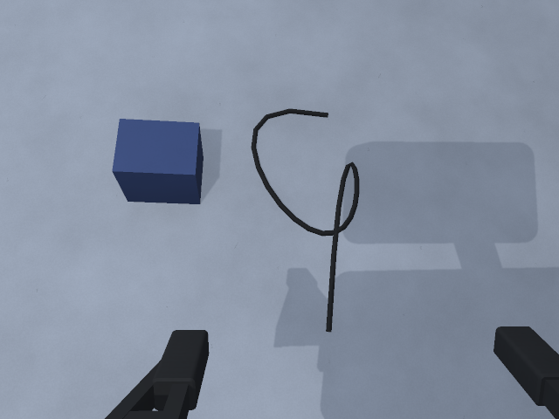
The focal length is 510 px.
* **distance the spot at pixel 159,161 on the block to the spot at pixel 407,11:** 8.5 inches
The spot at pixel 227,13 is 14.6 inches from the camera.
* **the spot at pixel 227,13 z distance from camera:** 14.6 inches
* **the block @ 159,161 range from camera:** 10.9 inches
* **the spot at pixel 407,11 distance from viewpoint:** 15.2 inches
